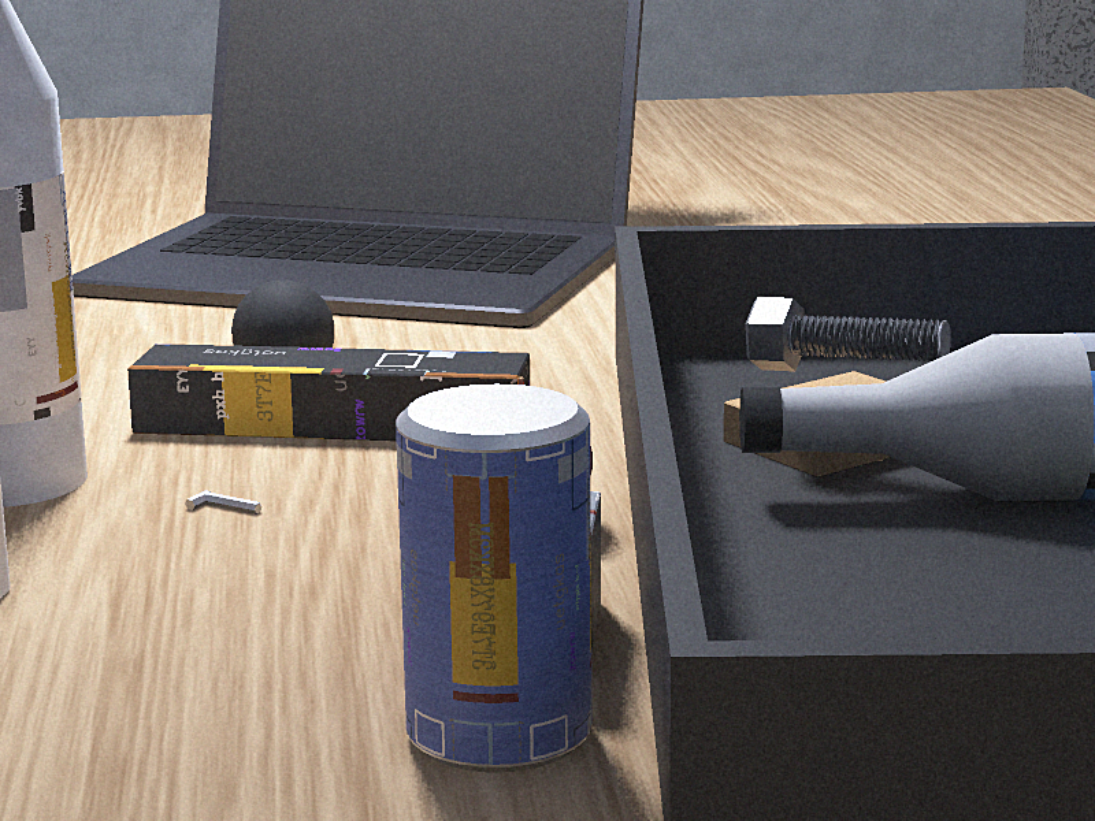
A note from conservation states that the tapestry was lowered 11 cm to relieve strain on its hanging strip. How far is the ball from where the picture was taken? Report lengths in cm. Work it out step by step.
Real size ≈ 5.2 cm
Edges: (234, 314), (330, 314)
Apparent size = 330 − 234 = 96 px
Focal length ≈ 2170 px
Depth = focal length × real size / apparent size = 2170 × 5.2 / 96 = 117.5 cm
